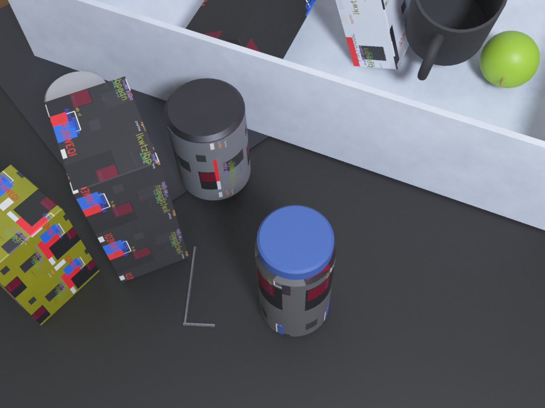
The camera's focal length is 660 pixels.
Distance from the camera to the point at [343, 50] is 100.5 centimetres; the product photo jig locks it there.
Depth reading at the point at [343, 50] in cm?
100.5 centimetres

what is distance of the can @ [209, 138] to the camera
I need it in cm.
76 centimetres

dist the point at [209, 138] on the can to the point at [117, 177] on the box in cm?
14.8 centimetres

